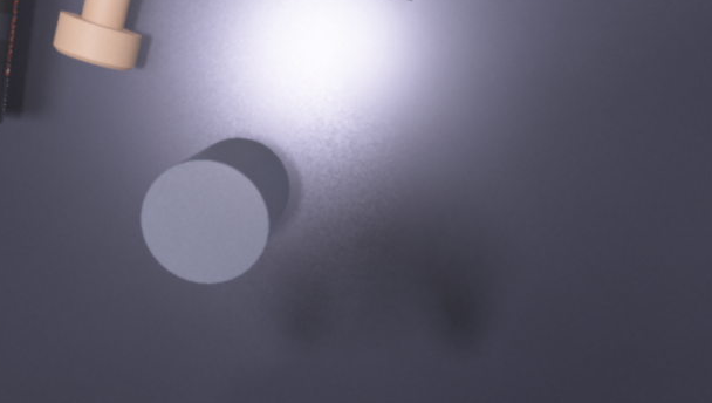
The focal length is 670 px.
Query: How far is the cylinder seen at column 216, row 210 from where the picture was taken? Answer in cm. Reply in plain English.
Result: Estimated at 14.6 cm.
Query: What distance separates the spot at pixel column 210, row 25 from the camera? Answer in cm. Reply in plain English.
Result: Its depth is about 17.9 cm.
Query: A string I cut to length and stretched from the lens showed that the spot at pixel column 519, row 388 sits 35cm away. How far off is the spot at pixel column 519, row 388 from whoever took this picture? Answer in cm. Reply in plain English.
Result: Depth: 35 cm.
